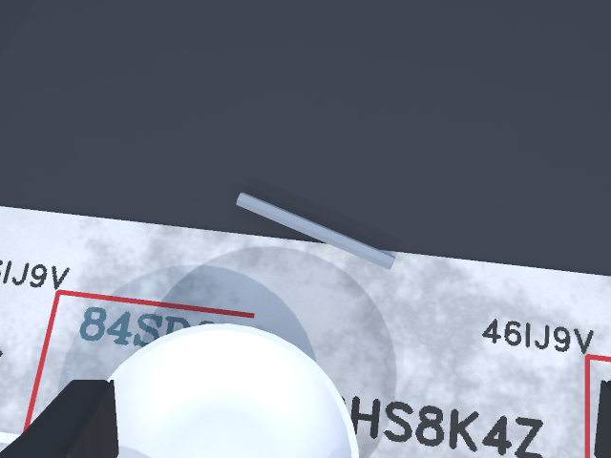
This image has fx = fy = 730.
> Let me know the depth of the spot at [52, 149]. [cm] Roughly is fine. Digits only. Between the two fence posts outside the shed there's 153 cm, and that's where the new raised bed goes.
38
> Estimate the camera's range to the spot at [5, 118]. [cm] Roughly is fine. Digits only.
38
